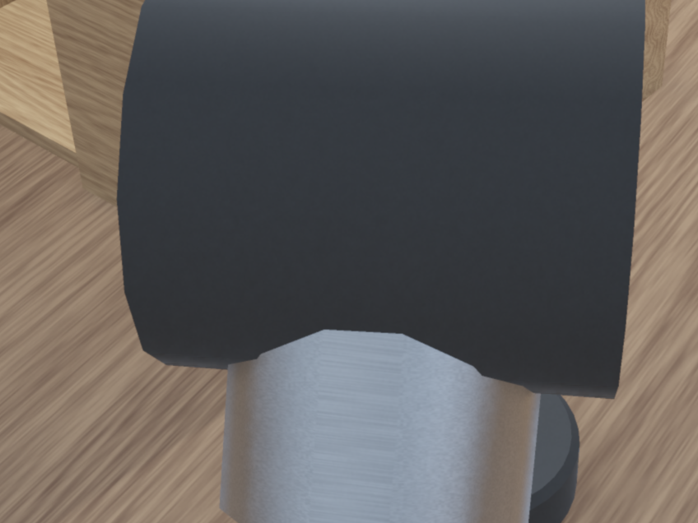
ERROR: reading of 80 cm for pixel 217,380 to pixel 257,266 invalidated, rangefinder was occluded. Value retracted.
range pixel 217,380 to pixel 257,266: 52.4 cm.
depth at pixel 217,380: 78.7 cm.
